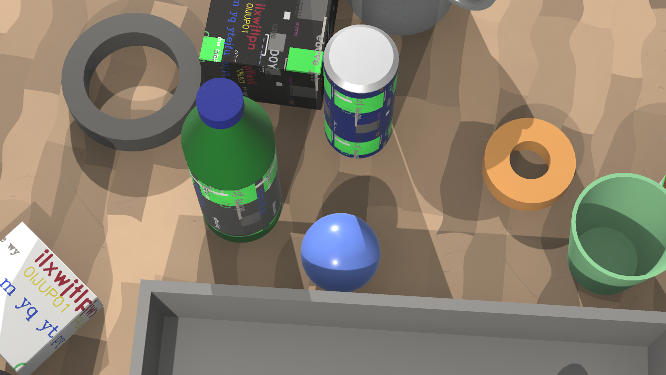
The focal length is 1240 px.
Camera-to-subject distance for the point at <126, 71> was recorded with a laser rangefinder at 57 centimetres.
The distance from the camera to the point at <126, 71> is 57 centimetres.
